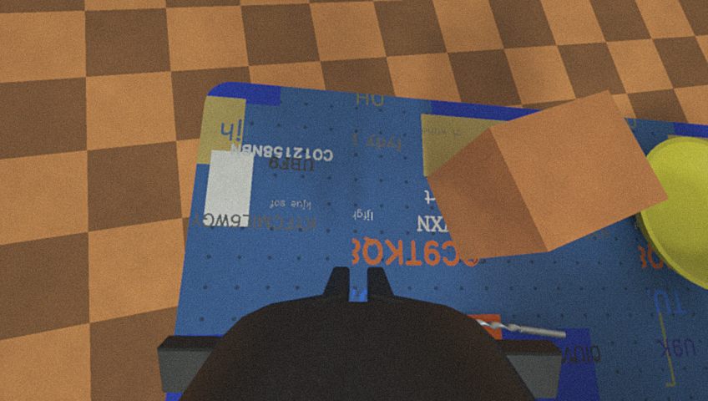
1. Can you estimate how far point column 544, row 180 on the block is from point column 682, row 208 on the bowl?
about 15.4 centimeters
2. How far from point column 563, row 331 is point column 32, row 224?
about 26.2 centimeters
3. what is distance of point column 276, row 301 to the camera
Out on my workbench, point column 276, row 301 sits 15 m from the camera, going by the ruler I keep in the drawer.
About 15 centimeters, going by the photo. Is 15 m a typo?
